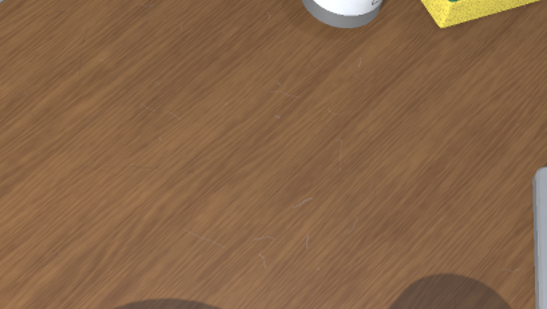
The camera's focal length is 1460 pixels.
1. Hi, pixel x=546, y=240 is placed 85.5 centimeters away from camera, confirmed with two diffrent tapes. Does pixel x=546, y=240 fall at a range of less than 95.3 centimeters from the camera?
yes
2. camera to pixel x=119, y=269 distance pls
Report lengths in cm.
80.8 centimeters
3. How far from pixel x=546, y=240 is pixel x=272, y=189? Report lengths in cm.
16.2 centimeters
